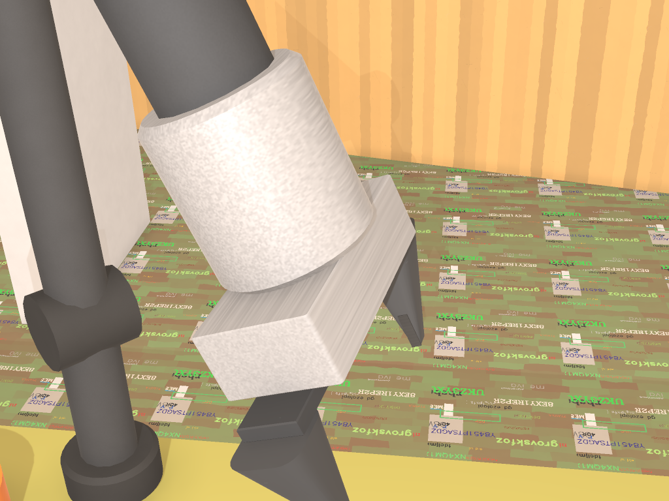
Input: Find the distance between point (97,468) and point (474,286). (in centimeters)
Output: 173.5 cm
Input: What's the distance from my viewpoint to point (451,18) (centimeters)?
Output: 273.7 cm
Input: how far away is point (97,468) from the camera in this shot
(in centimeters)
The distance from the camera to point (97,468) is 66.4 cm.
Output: 66.4 cm
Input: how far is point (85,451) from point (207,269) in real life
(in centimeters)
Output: 177.5 cm
